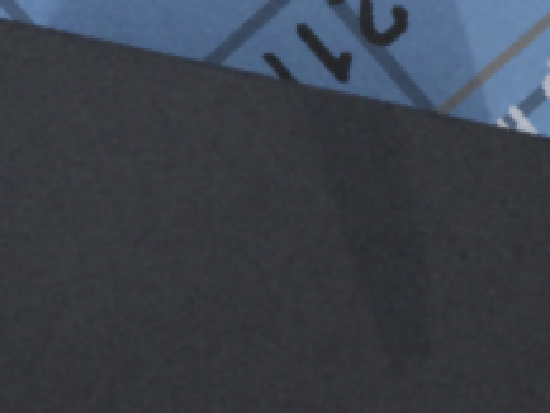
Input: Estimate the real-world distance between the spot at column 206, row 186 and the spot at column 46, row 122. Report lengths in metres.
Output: 0.024 m
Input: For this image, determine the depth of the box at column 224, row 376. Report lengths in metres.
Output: I'd estimate 0.143 m.
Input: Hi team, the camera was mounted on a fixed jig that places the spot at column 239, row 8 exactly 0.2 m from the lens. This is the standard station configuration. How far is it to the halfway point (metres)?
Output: That comes to 0.1 m.
